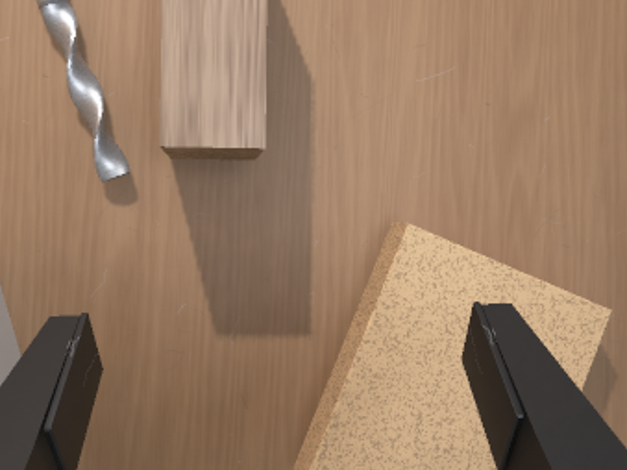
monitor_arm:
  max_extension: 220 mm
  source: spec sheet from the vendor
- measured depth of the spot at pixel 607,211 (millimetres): 263
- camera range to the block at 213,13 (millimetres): 186
